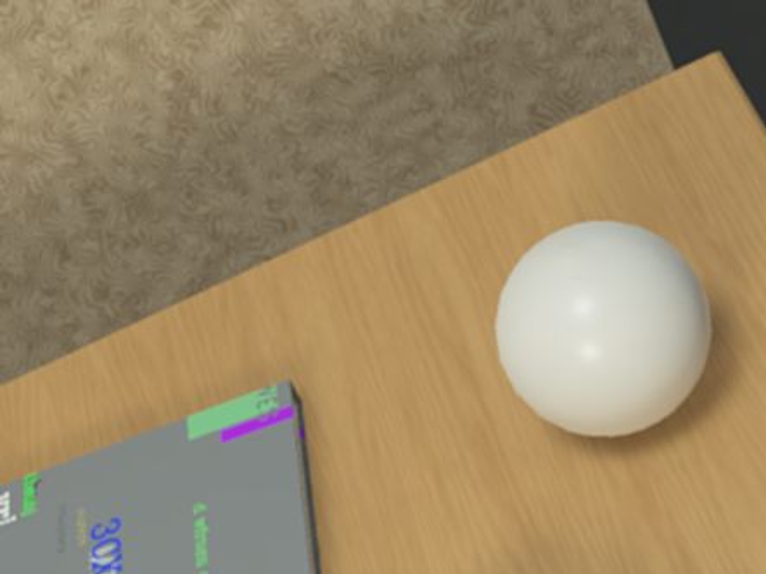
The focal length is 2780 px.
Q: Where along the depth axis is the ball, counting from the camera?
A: 83 centimetres
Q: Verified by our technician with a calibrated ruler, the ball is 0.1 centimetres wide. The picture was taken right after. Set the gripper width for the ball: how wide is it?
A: That 0.1 centimetres doesn't fit this picture. I'd estimate 6.5 centimetres.
